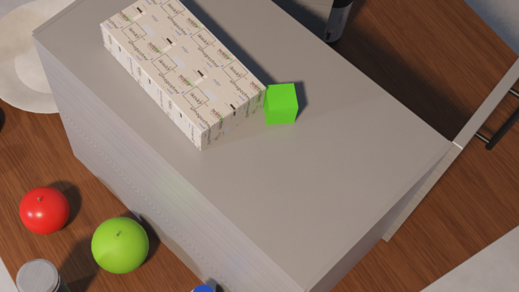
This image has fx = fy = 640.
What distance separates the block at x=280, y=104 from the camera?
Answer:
About 0.688 m
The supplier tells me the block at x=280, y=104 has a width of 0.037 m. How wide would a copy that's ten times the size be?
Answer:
0.37 m
